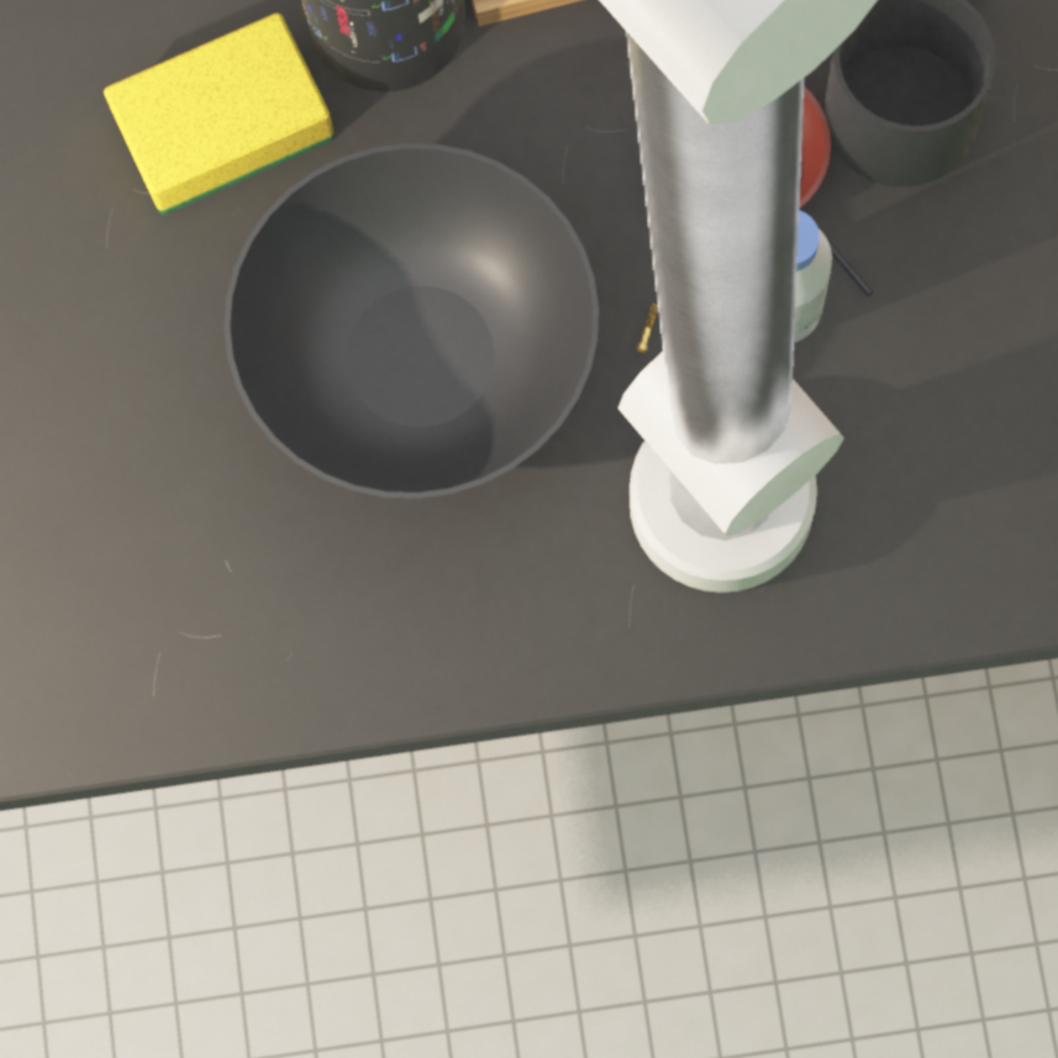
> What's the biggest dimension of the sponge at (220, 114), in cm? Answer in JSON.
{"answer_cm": 11}
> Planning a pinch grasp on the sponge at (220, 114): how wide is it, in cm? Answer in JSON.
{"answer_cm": 8}
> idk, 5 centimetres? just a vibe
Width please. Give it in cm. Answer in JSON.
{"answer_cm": 8}
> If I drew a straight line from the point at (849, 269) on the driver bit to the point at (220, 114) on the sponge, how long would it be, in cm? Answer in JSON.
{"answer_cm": 35}
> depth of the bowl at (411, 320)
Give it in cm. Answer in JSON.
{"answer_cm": 160}
